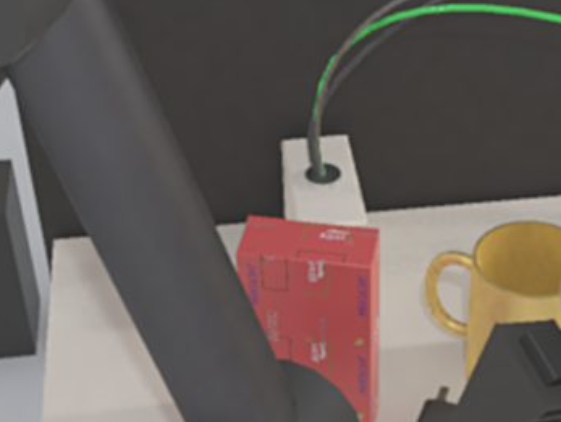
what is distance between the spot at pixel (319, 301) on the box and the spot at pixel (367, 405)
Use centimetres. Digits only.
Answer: 9.4
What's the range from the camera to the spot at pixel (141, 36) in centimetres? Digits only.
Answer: 100.7
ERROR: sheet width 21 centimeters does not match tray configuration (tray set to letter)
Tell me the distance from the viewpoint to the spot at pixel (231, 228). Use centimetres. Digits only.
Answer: 111.2
